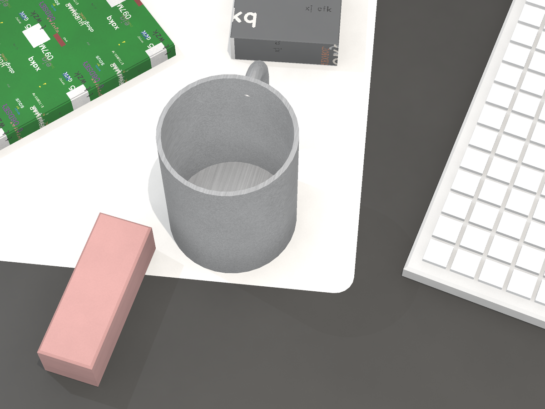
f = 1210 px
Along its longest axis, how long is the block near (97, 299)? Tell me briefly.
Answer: I'd say 0.107 m.
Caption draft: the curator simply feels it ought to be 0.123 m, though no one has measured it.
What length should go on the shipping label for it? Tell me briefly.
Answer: My estimate is 0.107 m.
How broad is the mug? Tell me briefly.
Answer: Around 0.084 m across.
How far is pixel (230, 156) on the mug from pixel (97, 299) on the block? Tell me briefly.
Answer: I get 0.144 m.
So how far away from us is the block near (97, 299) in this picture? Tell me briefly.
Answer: It's roughly 0.754 m from the lens.
